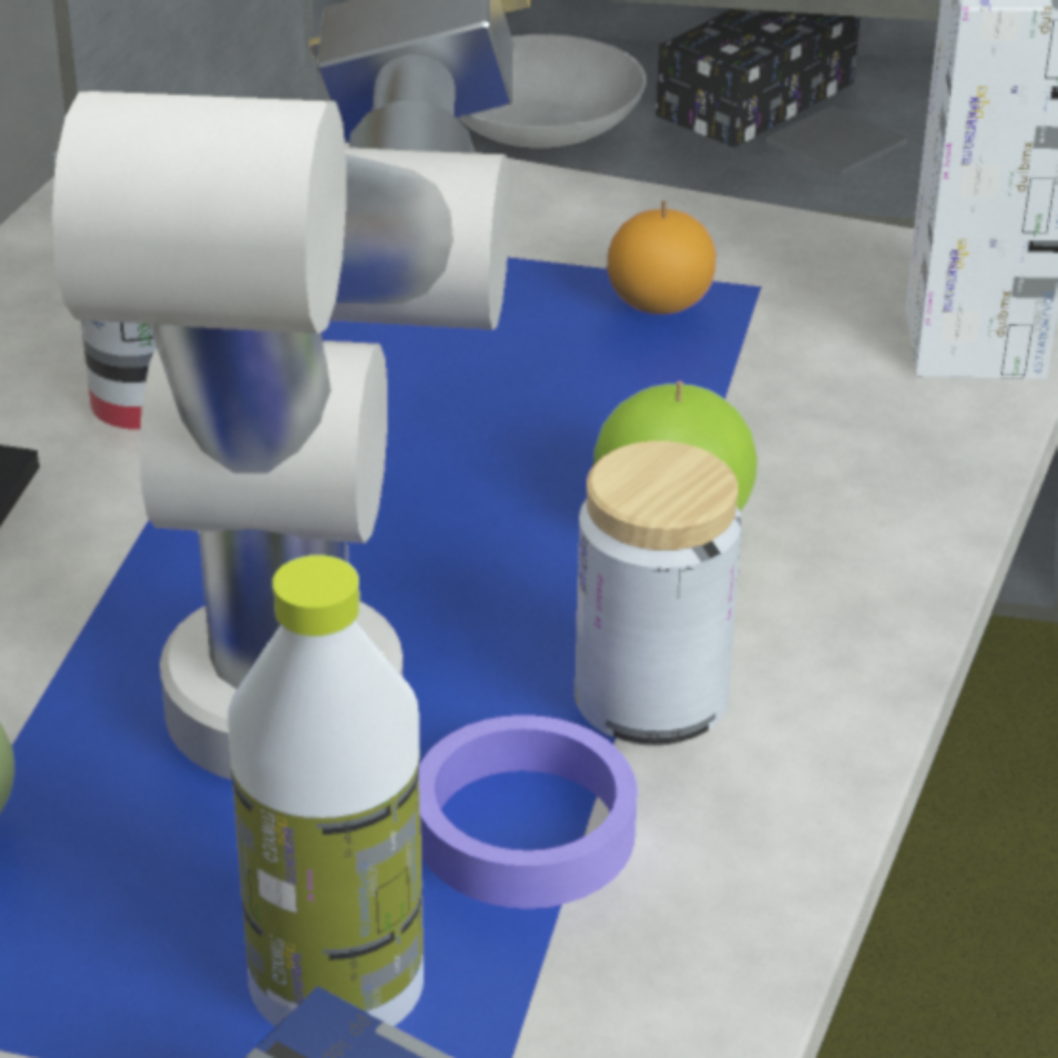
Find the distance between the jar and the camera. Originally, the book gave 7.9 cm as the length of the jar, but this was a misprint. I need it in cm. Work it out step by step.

True span ≈ 13.2 cm
Opposite edges: (651, 744), (663, 443)
Span in pixels = sqrt((663 - 651)^2 + (744 - 443)^2) = 301 px
Focal length ≈ 2510 px
Depth = focal length * true span / span in pixels = 2510 * 13.2 / 301 = 110.1 cm
